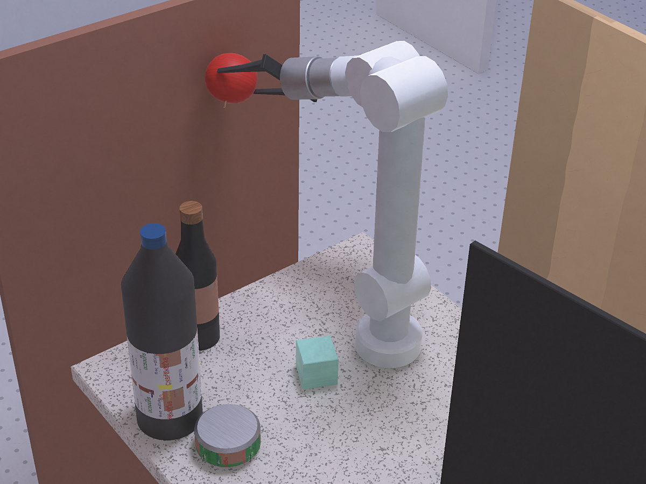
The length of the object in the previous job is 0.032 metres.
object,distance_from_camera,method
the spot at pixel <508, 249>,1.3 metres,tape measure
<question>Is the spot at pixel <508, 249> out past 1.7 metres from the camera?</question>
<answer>No.</answer>
